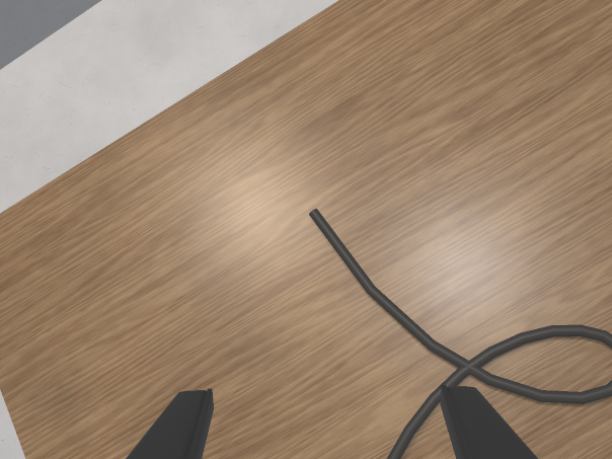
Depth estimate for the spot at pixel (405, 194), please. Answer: 368 millimeters
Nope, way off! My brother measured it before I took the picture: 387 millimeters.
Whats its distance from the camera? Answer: 387 millimeters
